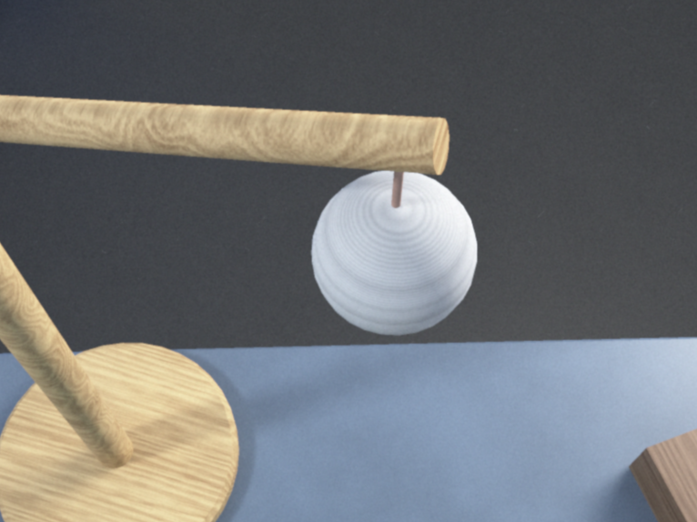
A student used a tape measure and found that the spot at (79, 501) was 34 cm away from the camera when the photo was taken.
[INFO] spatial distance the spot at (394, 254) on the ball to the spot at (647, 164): 108.5 cm
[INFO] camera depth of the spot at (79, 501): 34 cm
